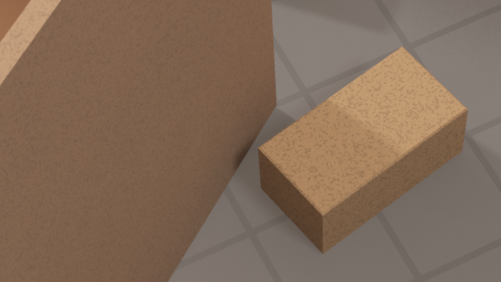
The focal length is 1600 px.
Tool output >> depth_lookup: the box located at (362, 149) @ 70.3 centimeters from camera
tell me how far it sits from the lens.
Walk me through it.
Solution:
Distance = 70.3 cm (as stated)
Answer: 70.3 cm
